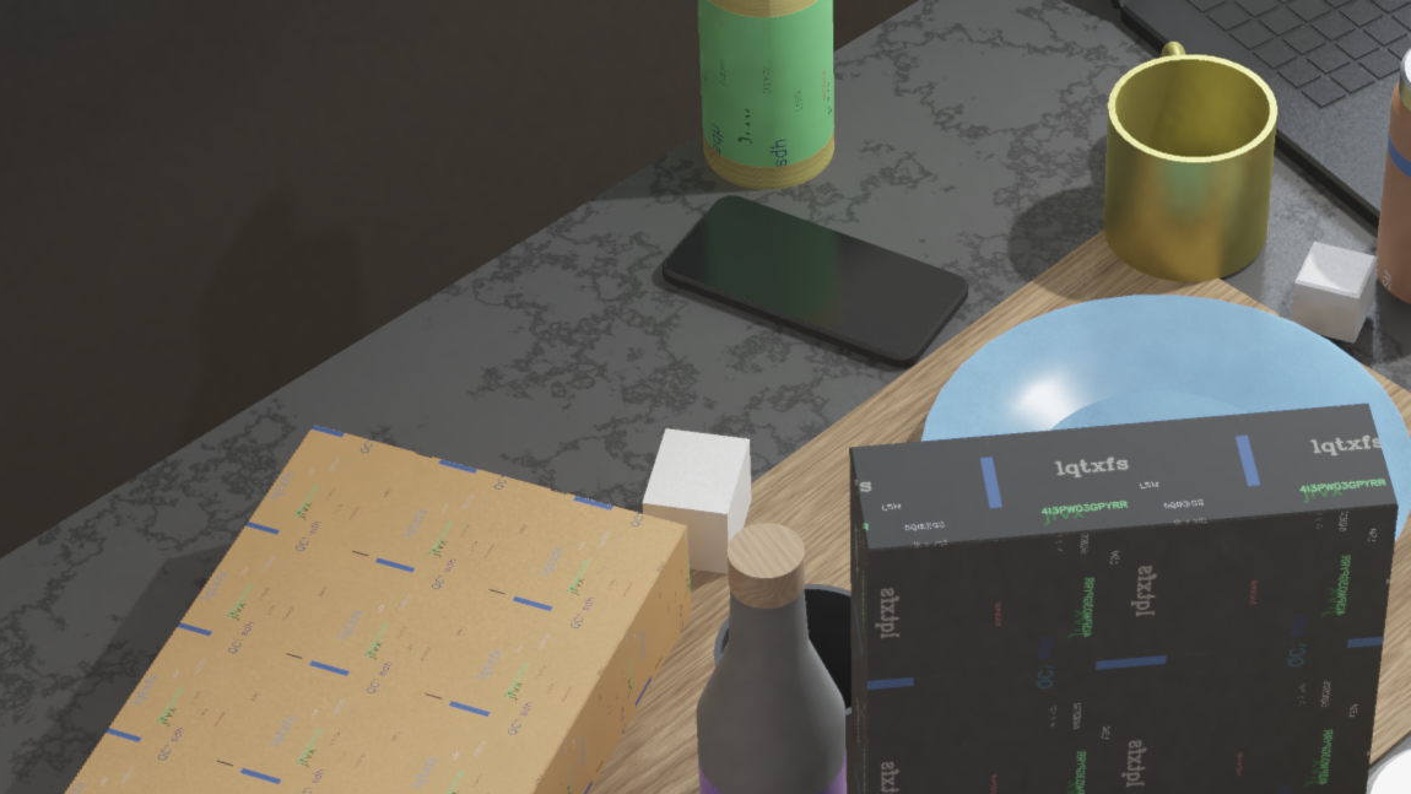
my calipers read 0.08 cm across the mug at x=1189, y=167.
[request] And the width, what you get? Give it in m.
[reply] Roughly 0.08 m. The 0.08 cm figure must have the wrong number or unit.
